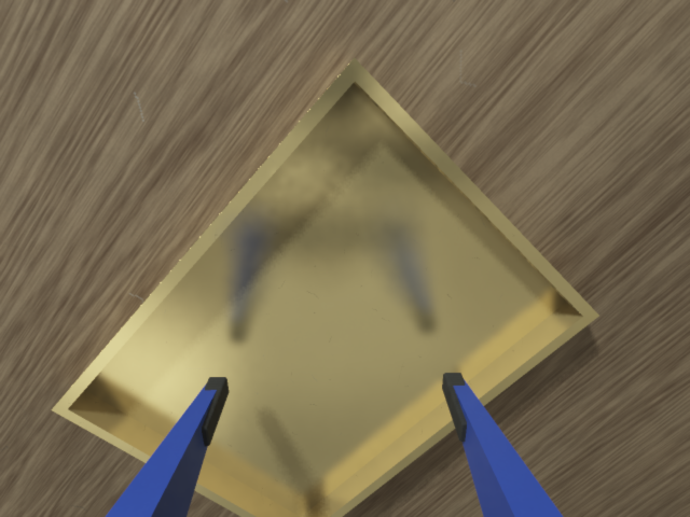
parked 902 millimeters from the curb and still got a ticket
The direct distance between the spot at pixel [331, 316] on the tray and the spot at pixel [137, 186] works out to 80 millimeters.
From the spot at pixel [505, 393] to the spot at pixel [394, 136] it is 118 millimeters.
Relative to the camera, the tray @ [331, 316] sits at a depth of 158 millimeters.
